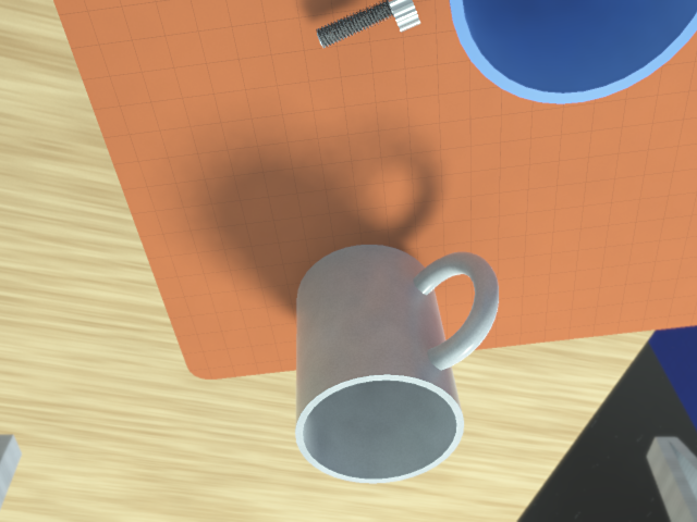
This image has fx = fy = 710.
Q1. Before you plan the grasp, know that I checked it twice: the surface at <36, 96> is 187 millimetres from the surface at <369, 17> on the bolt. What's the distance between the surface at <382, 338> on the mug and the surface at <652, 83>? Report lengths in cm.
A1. 20.8 cm

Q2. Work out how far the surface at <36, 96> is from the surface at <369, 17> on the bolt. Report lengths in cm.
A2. 18.7 cm

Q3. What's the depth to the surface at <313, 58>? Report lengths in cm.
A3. 38 cm

